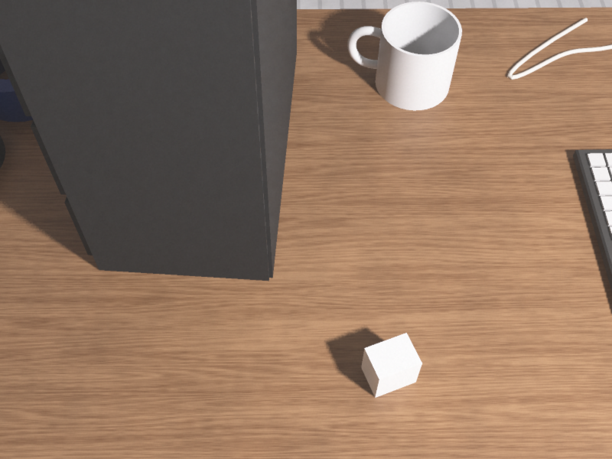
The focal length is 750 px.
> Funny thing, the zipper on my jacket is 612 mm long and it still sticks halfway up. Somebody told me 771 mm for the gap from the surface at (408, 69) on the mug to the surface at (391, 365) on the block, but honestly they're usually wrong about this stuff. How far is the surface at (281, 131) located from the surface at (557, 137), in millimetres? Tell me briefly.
Around 323 mm, point to point.
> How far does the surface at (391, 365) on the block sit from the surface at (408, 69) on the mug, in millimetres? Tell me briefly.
Straight line: 338 mm.
